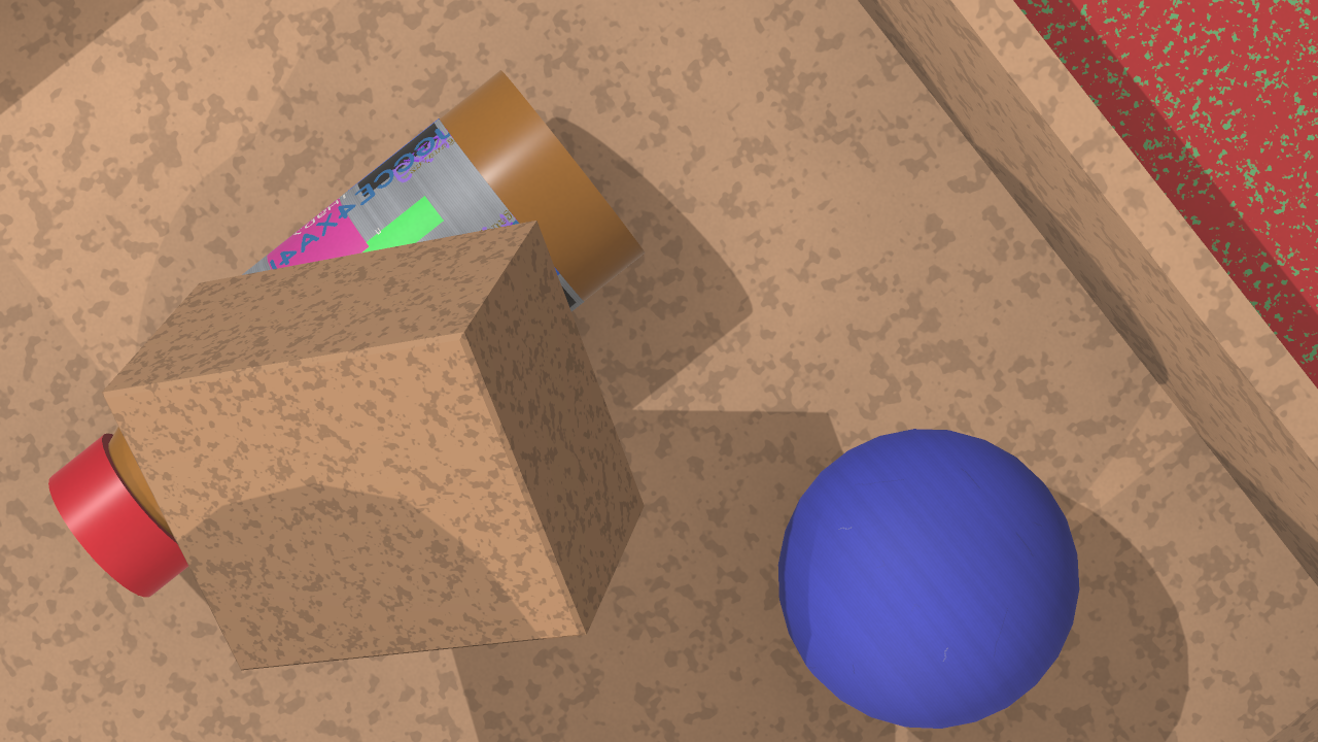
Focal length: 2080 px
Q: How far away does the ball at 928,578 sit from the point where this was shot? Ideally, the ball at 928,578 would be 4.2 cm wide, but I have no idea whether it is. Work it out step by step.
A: Real size ≈ 5.5 cm
Opposite edges: (778, 578), (1078, 578)
Size in pixels = 1078 - 778 = 300 px
Depth = focal length × real size / size in pixels = 2080 × 5.5 / 300 = 38.1 cm
